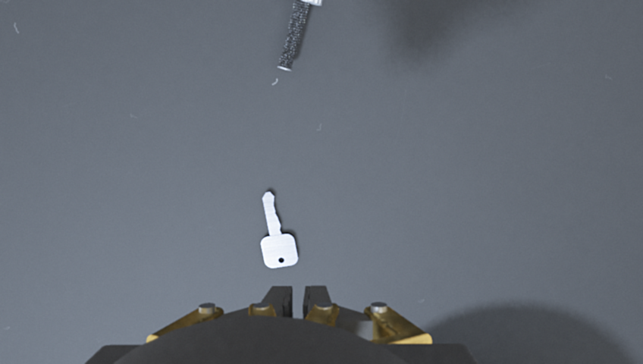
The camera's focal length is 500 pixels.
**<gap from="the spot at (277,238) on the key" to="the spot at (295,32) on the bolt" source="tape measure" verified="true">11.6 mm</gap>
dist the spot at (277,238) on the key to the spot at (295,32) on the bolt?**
That 11.6 mm doesn't fit this picture. I'd estimate 11.6 centimeters.

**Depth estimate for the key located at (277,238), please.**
About 28.9 centimeters.

